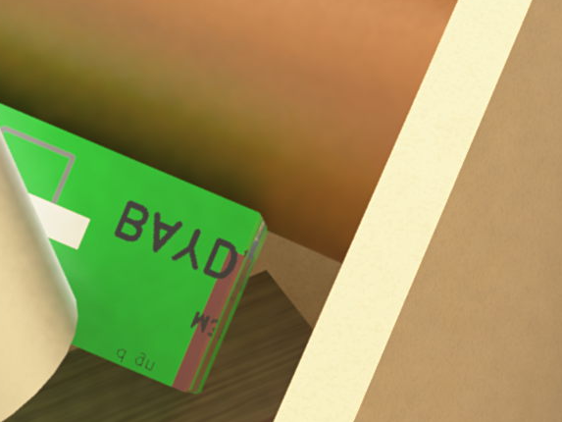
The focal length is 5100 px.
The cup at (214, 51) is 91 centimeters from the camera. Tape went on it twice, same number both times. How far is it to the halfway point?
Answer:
45.5 centimeters.
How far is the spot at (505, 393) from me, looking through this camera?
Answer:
85.4 centimeters.
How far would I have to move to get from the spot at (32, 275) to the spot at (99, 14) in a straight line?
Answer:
8.9 centimeters.
